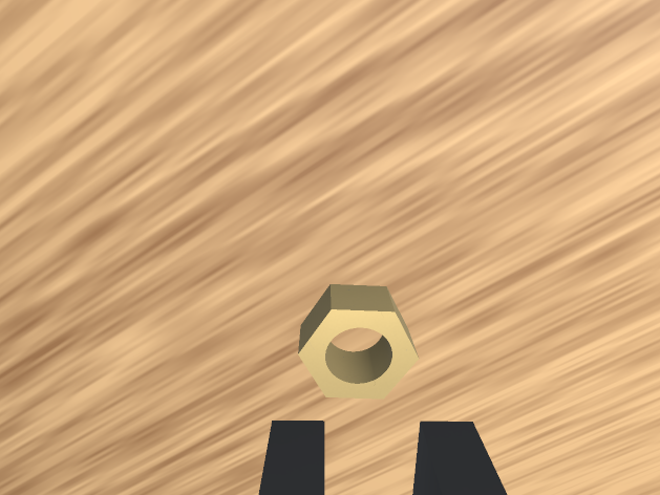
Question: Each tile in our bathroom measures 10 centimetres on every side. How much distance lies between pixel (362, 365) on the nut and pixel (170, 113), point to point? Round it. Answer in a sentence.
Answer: They're about 10 centimetres apart.

